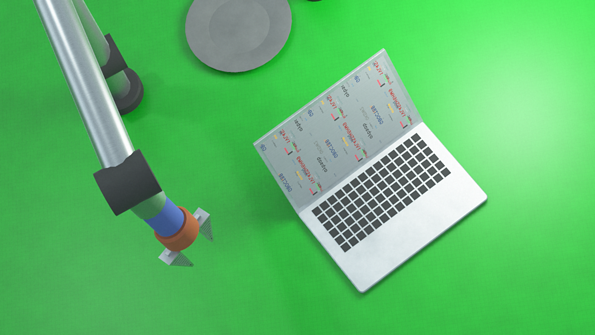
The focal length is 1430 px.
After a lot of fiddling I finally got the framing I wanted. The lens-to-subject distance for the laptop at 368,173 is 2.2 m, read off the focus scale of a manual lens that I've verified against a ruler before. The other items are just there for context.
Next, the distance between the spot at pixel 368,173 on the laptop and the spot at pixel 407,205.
It comes to 0.08 m.

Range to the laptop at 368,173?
That's 2.2 m.

